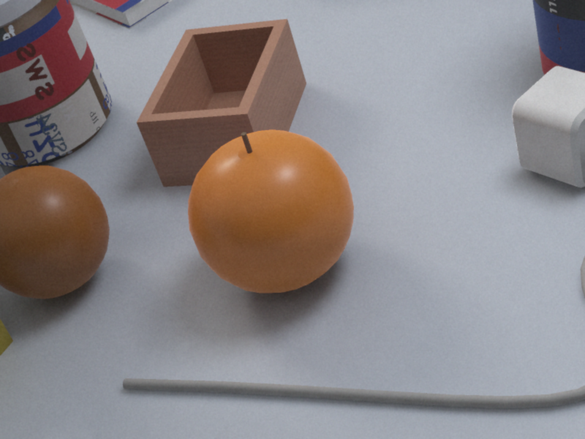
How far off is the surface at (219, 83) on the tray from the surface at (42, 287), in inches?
7.5

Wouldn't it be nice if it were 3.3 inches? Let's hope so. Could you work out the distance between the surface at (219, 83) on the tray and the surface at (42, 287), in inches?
7.5

